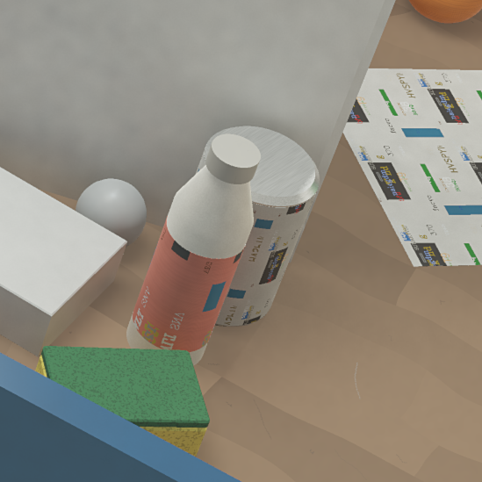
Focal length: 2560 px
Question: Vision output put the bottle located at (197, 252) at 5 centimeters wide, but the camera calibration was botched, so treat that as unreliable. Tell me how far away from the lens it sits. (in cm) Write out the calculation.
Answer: Physical span ≈ 4.9 cm
Endpoints: (162, 233), (238, 261)
Span in the image = √((238 - 162)² + (261 - 233)²) = 81 px
Distance = focal length × physical span / span in the image = 2560 × 4.9 / 81 = 154.9 cm
